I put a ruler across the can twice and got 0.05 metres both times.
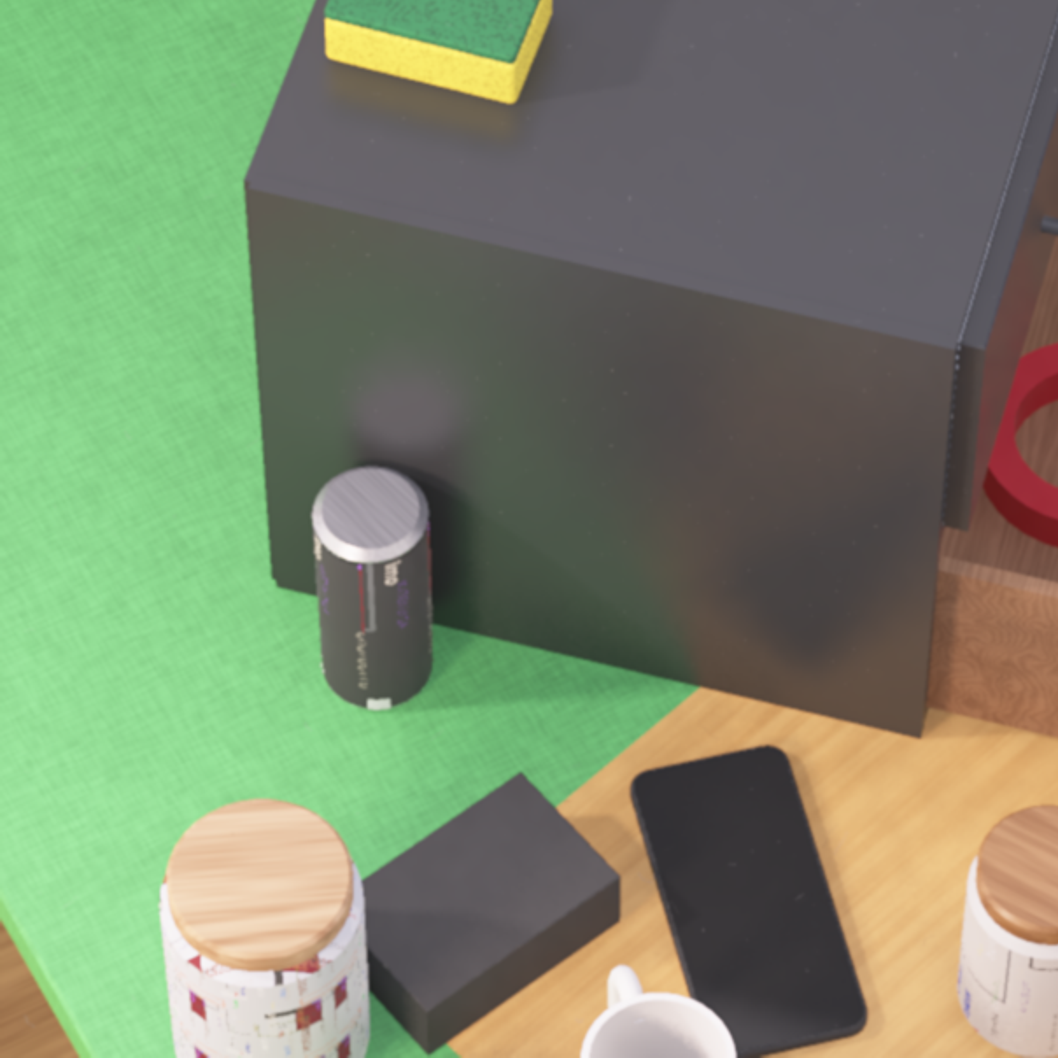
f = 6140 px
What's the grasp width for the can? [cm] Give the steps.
Actual size = 5.0 cm (as stated)
So the width is 5.0 cm.
